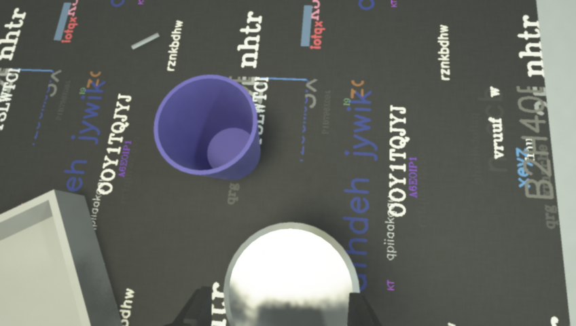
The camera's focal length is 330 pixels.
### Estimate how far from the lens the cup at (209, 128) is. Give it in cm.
30 cm.

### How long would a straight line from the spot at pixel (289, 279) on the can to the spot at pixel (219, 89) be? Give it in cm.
15.3 cm.

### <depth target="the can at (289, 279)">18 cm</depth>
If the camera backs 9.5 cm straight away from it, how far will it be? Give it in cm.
27.5 cm.

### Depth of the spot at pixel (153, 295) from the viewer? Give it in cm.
29.4 cm.

